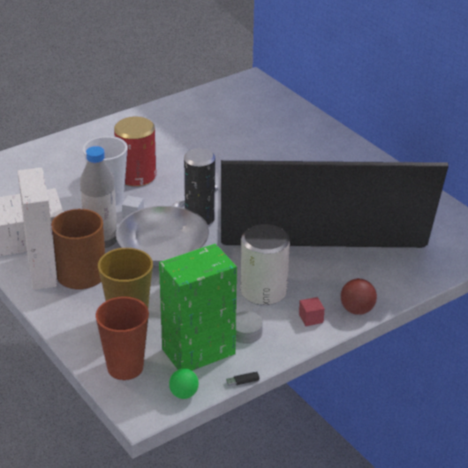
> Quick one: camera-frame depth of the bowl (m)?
1.94 metres
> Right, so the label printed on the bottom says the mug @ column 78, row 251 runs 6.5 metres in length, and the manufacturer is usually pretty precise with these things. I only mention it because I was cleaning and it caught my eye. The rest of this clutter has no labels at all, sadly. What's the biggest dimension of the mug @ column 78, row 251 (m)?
That 6.5 metres doesn't fit this picture. I'd estimate 0.13 metres.
